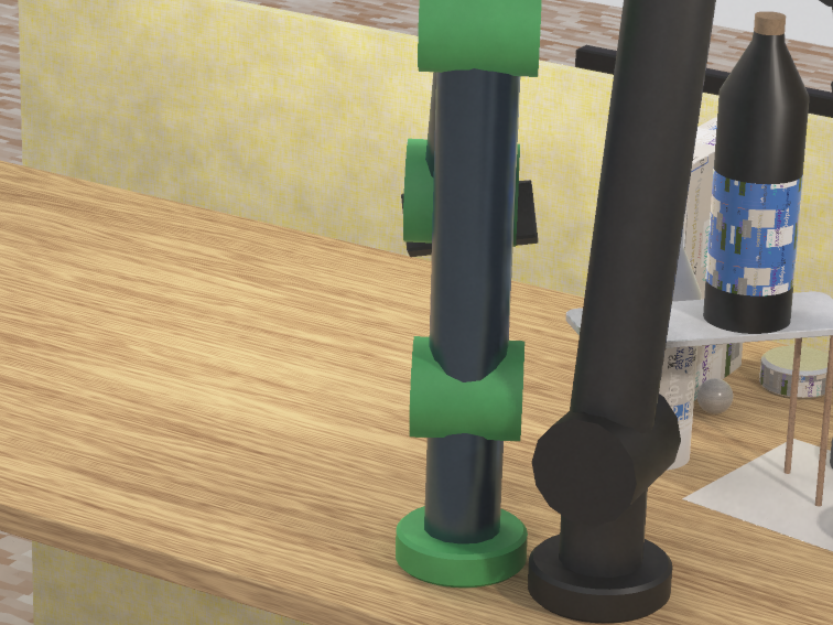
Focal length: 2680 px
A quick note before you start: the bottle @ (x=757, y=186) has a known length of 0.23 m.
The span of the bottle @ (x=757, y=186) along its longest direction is 0.23 m.
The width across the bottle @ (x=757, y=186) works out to 0.06 m.
